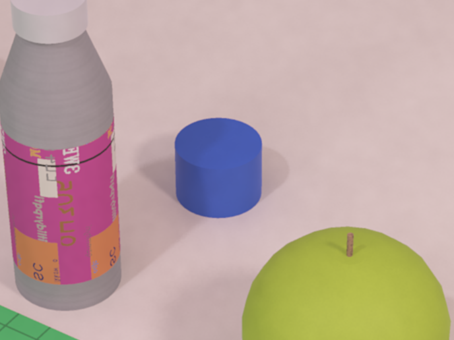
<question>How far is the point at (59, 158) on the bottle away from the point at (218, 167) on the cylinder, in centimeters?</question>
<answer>10.6</answer>
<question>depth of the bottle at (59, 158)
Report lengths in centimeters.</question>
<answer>80.9</answer>
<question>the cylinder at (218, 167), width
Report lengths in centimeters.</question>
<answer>3.9</answer>
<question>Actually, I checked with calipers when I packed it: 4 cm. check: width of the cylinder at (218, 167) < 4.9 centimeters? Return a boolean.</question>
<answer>True</answer>
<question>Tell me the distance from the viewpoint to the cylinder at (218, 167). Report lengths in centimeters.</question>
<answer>91.6</answer>
